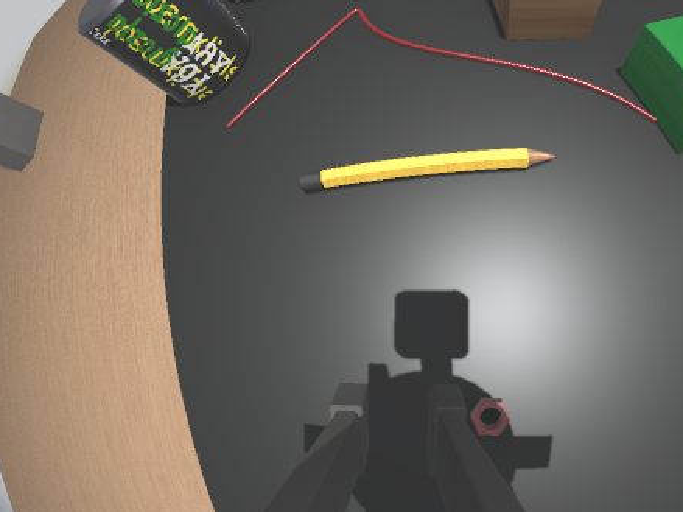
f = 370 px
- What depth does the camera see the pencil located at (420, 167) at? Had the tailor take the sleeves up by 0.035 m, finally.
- 0.171 m
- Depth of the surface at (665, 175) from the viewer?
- 0.136 m
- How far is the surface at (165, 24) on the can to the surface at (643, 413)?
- 0.333 m
